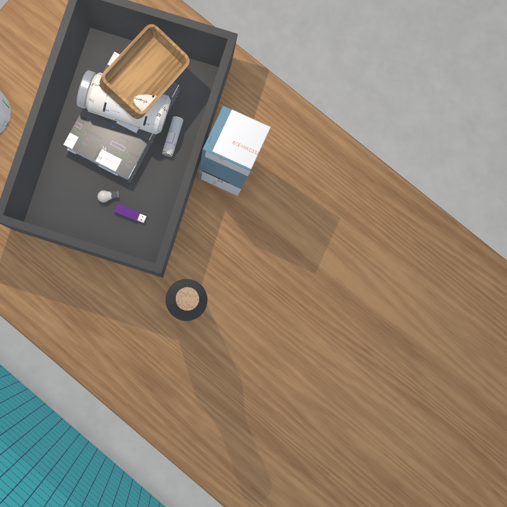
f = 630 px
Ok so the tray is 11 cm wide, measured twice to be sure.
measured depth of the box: 109 cm
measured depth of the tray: 122 cm
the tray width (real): 11 cm
